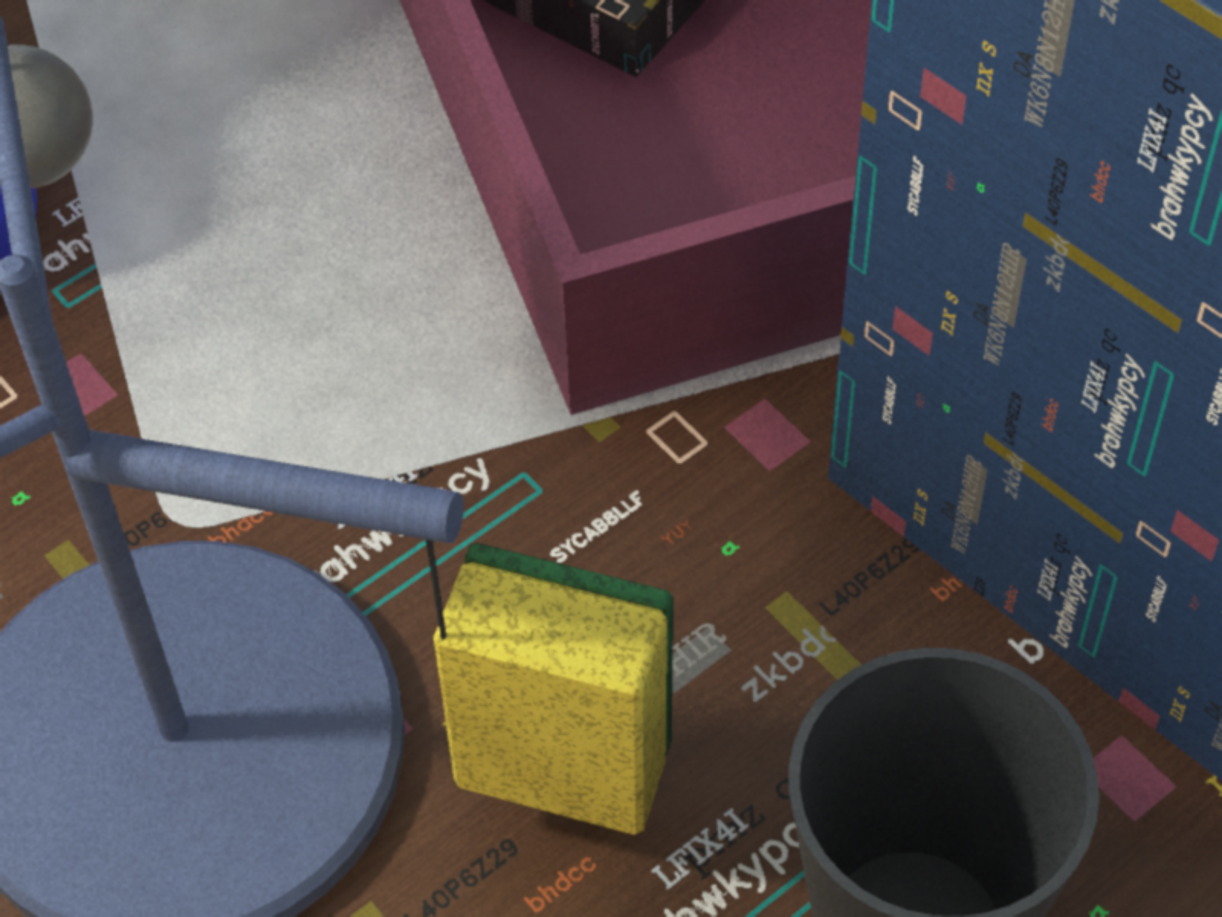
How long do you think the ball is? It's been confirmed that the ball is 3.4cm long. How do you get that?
Real size = 3.4 cm (given)
There's nothing to calculate: the length is 3.4 cm.
